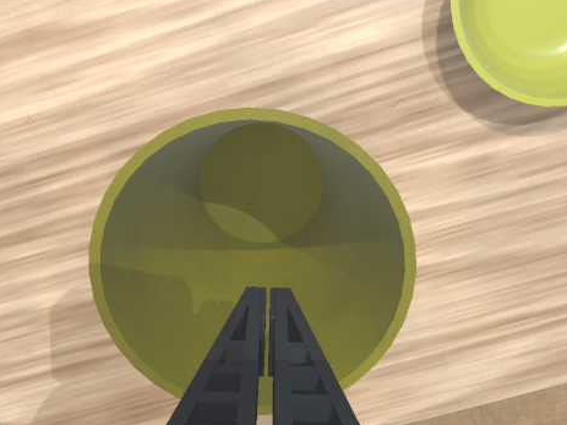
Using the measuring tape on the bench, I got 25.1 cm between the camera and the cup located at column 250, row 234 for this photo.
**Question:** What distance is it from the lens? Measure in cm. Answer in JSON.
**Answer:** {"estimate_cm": 25.1}

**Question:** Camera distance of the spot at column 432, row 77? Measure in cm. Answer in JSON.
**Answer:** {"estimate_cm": 23.7}

